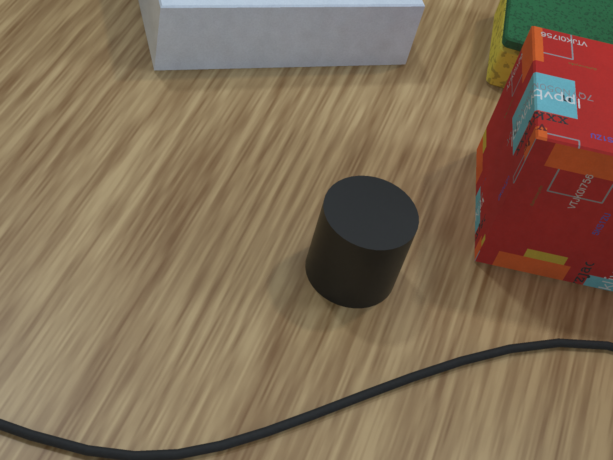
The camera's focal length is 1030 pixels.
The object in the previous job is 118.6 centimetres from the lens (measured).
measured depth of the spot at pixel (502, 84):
50.4 centimetres
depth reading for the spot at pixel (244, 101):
46.7 centimetres
